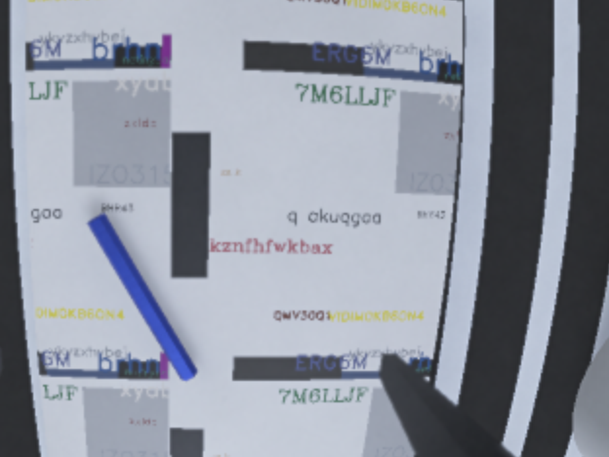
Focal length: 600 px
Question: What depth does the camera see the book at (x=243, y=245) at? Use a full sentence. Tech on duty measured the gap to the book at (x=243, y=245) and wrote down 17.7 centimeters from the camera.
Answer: The camera depth at the book at (x=243, y=245) is 17.7 centimeters.

